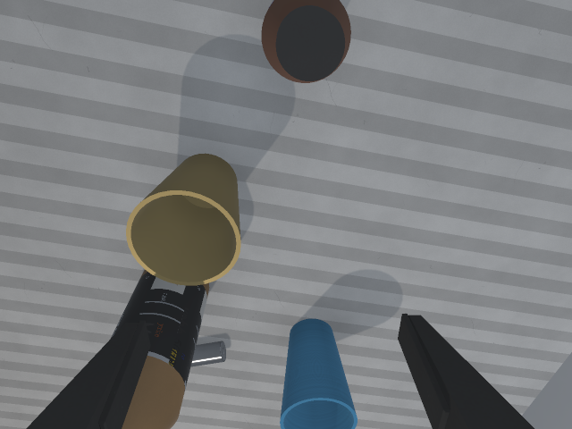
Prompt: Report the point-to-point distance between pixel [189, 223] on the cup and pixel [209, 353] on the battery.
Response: Somewhere around 162 mm.

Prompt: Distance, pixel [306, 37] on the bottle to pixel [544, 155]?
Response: ~253 mm

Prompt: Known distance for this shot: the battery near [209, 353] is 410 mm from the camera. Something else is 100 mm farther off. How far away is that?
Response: Going by the figure you gave, it's 510 mm.

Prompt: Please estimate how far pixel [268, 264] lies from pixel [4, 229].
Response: Straight line: 238 mm.

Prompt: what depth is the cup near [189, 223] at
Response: 319 mm from the camera.

